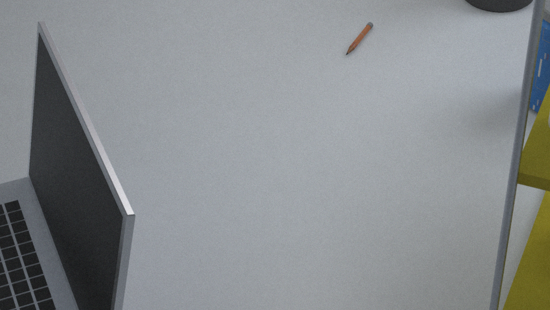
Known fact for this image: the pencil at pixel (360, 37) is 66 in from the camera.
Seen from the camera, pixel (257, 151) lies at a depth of 58 in.
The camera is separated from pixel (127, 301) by 50 in.
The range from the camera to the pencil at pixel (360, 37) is 66 in.
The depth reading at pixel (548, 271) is 50 in.
